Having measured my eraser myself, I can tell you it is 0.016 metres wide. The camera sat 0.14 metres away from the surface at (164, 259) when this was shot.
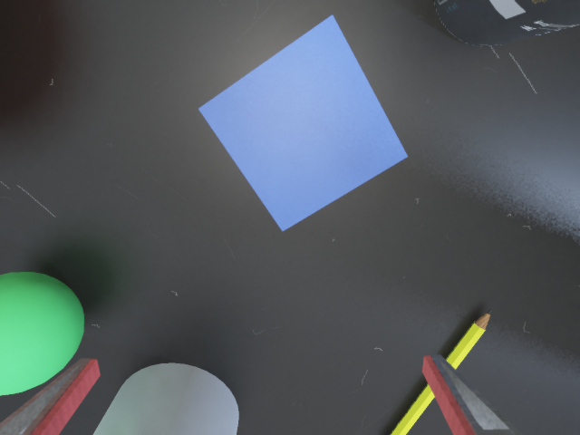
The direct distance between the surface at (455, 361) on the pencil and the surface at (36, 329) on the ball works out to 0.155 metres.
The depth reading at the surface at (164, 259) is 0.14 metres.
